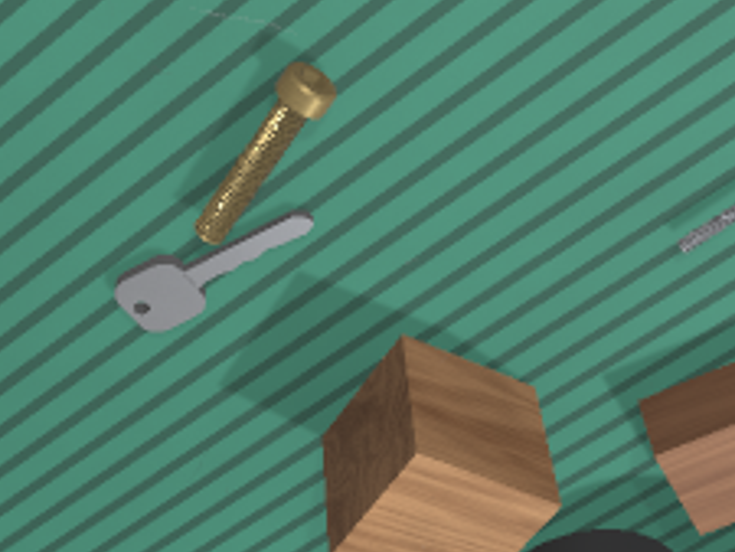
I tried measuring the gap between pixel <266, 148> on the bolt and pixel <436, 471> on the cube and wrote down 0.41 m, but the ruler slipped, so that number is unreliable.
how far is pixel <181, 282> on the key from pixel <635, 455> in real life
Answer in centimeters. About 14 centimetres apart.
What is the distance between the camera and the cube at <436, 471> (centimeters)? Maybe 33.9 centimetres.
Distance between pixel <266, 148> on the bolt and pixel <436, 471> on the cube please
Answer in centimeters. It's about 8.6 centimetres.
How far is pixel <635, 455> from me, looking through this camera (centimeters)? The depth is 40.2 centimetres.
